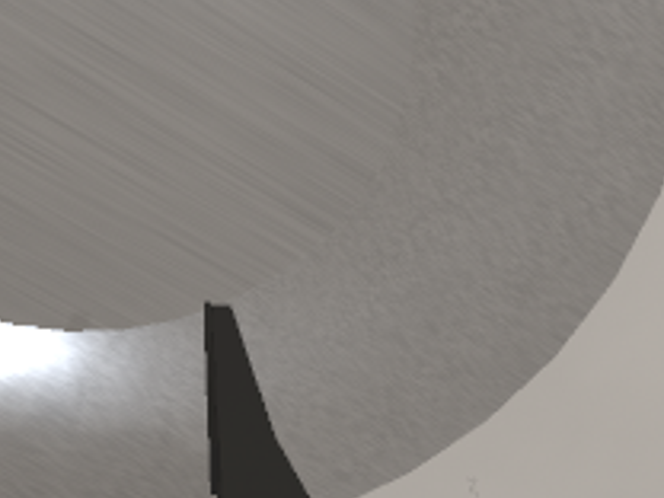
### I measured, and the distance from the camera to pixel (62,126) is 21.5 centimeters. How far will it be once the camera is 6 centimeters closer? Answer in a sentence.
It works out to 15.5 centimeters.

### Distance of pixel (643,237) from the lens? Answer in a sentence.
The z-distance from the camera to pixel (643,237) is 24.1 centimeters.

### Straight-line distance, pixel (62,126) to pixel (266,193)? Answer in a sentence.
Pixel (62,126) and pixel (266,193) are 3.9 centimeters apart.

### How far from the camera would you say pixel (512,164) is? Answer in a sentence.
The distance between the lens and pixel (512,164) is 21.9 centimeters.

